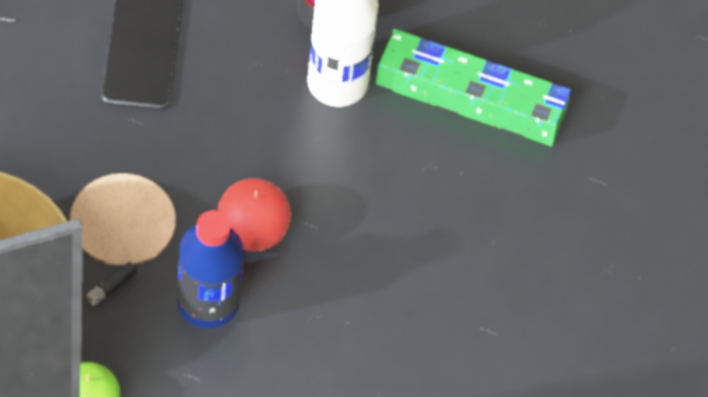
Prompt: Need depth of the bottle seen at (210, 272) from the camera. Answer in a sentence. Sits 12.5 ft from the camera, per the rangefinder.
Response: It's 12.5 ft, as stated.

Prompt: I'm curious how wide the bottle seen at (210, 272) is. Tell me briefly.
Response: 0.2 ft wide.

